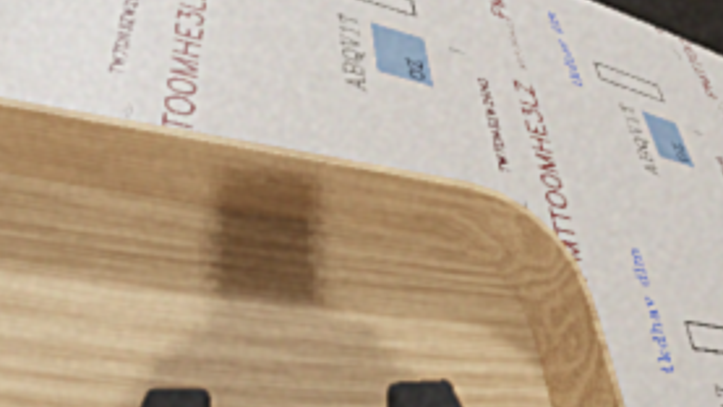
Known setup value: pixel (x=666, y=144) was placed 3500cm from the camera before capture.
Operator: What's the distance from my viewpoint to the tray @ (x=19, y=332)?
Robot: 21cm.
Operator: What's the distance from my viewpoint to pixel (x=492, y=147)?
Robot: 35cm.
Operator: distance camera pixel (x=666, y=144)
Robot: 3500cm can't be right. It looks like about 43cm.
